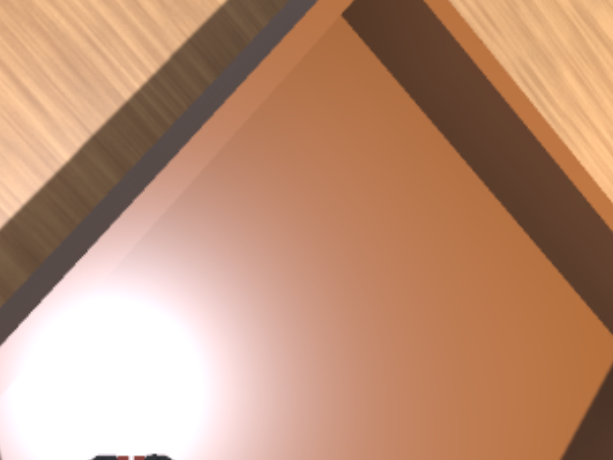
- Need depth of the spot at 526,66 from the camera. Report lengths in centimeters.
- 33.5 centimeters.
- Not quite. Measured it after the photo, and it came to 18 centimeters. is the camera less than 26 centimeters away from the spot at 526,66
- Yep.
